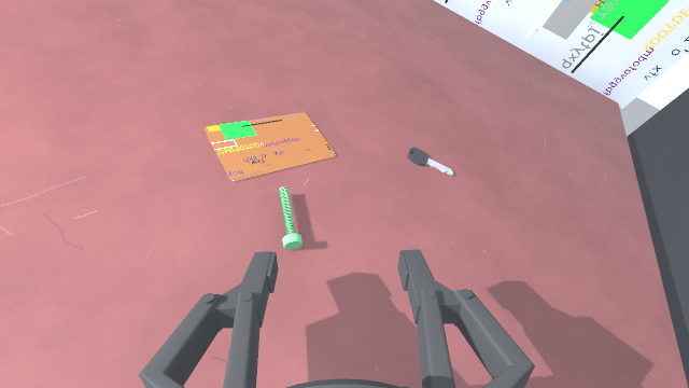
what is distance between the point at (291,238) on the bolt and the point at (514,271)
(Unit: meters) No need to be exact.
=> 0.17 m
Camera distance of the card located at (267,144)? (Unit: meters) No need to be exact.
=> 0.25 m
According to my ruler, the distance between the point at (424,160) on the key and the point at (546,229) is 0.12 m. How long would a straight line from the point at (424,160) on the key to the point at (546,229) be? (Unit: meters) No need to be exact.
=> 0.12 m
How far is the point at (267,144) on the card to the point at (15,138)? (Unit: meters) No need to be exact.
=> 0.14 m
